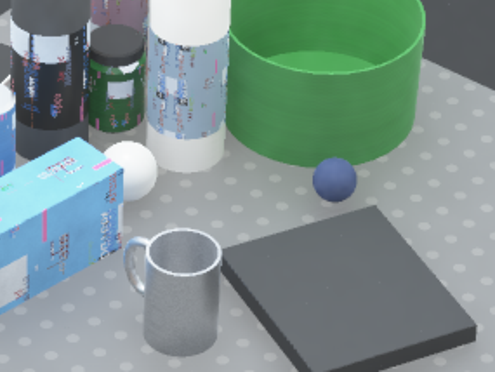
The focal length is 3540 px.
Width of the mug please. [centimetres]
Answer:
8cm
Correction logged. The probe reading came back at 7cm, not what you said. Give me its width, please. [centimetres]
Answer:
7cm
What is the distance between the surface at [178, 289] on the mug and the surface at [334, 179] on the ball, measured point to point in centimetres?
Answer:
25cm
